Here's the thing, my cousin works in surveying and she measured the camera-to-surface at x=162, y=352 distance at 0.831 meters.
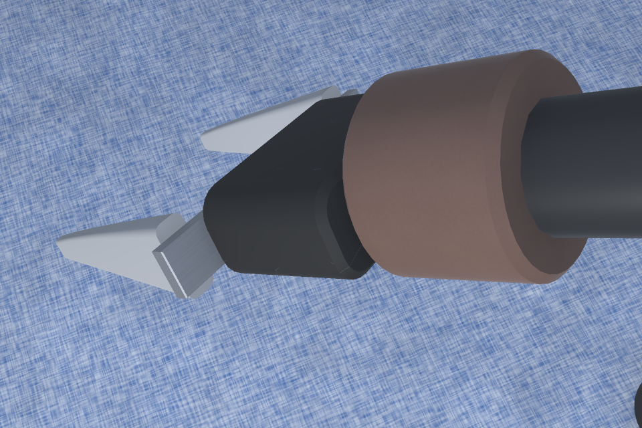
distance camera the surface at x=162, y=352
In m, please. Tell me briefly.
Based on your figure, 0.831 meters.
